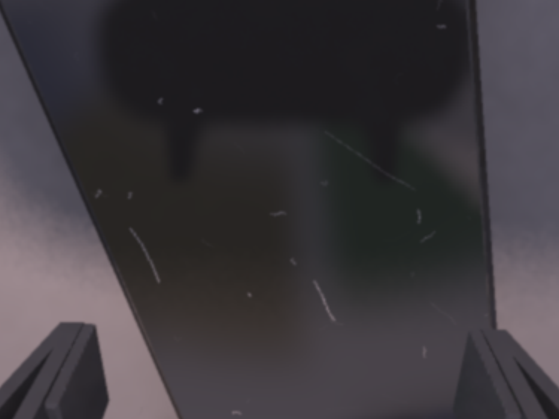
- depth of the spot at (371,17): 9cm
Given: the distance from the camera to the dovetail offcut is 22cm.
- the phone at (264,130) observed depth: 9.8cm
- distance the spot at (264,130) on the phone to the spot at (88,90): 3.1cm
